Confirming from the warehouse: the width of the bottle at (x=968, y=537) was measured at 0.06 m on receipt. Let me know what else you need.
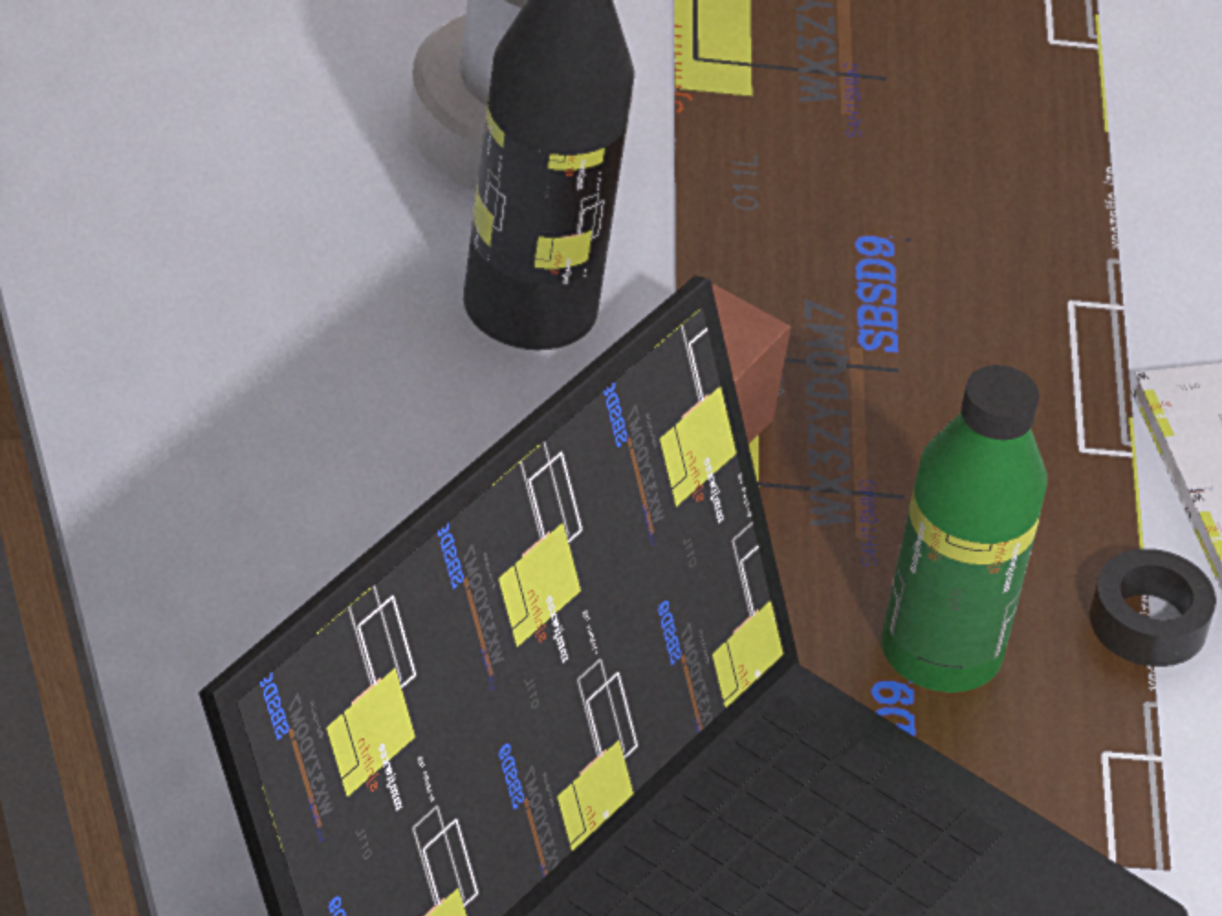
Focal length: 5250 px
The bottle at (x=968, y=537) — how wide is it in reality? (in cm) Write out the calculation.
Physical span ≈ 6.0 cm (as stated)
Answer: 6.0 cm
